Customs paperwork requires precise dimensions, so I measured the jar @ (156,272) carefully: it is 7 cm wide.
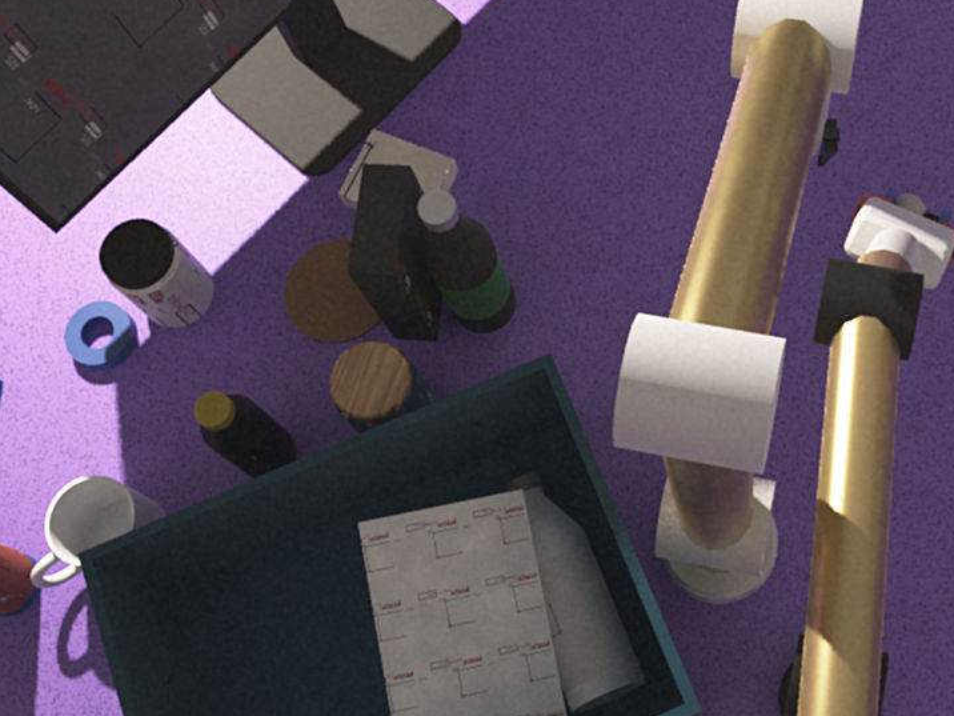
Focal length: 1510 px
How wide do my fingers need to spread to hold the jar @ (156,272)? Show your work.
Real span = 7.0 cm (your figure)
So the width is 7.0 cm.
